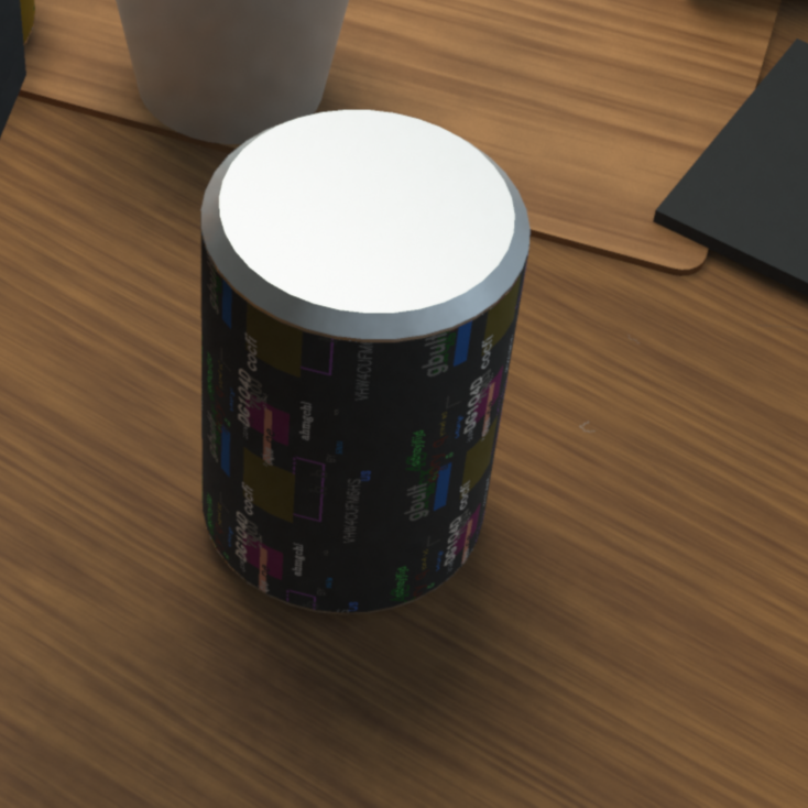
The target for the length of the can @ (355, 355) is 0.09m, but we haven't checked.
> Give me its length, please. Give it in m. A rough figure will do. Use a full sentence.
Along its longest axis, the can @ (355, 355) measures 0.13m.
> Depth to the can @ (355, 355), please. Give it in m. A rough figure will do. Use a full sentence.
In camera coordinates, the can @ (355, 355) has a depth of 0.42m.
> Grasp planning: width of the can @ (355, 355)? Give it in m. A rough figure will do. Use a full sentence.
The can @ (355, 355) measures 0.07m across.
